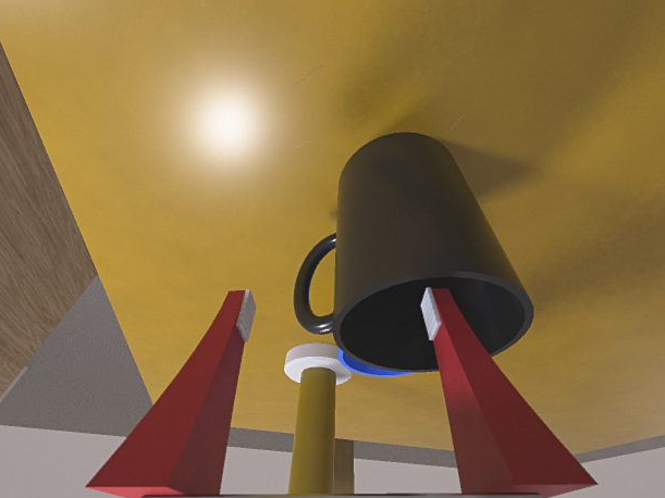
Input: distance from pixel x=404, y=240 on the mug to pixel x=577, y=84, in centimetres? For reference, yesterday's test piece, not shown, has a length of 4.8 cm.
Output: 13.7
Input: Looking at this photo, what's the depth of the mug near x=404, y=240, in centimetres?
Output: 10.8
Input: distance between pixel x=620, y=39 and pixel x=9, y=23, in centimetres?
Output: 29.2
